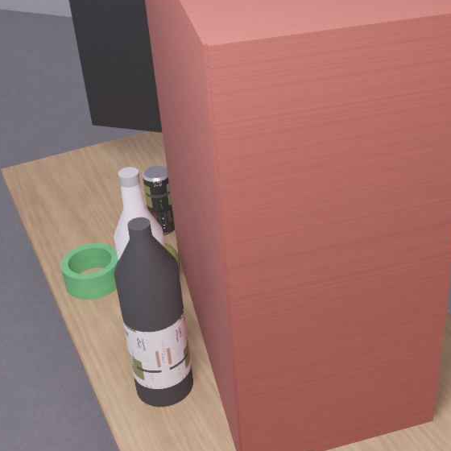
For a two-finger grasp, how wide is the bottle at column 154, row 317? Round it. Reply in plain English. The physical width of the bottle at column 154, row 317 comes out to 9 cm.
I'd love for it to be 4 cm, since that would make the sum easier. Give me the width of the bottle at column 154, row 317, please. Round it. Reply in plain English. Width-wise, the bottle at column 154, row 317 comes in at 9 cm.
